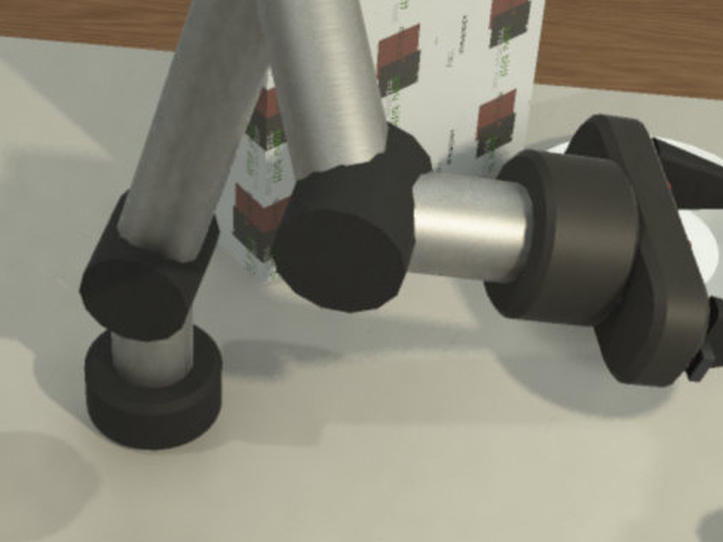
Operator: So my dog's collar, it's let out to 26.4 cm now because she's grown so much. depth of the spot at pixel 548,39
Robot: 272.4 cm.
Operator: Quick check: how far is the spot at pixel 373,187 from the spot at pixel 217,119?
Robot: 13.1 cm.
